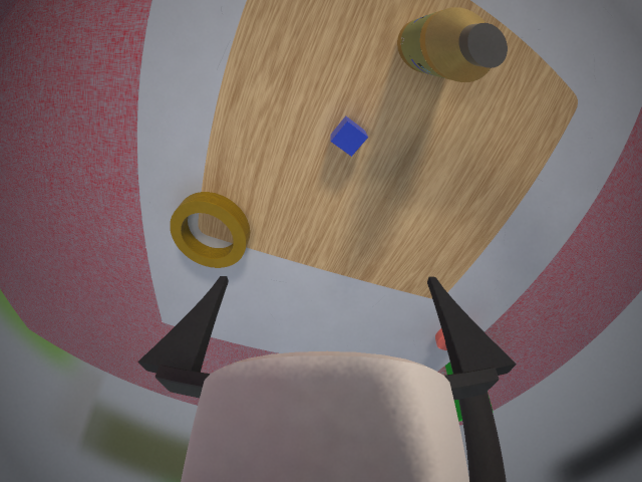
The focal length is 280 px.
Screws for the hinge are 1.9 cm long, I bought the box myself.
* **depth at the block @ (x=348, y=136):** 25.6 cm
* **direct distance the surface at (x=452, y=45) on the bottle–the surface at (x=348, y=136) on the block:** 13.8 cm
